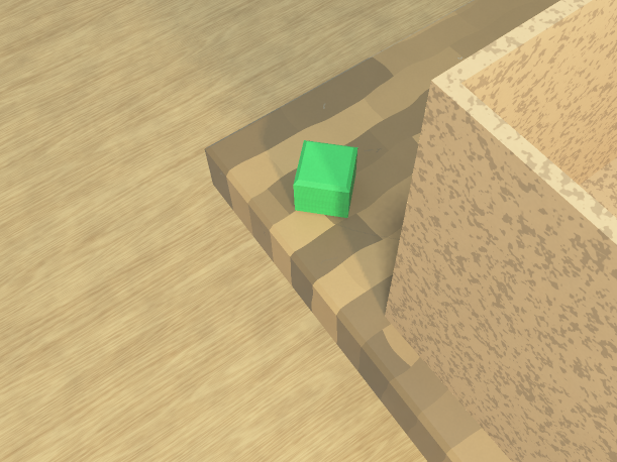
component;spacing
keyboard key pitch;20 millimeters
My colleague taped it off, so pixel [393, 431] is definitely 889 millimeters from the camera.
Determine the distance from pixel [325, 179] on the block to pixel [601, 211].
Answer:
110 millimeters
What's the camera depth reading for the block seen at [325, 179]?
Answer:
205 millimeters
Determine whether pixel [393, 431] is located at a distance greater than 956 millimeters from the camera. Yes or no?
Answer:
No
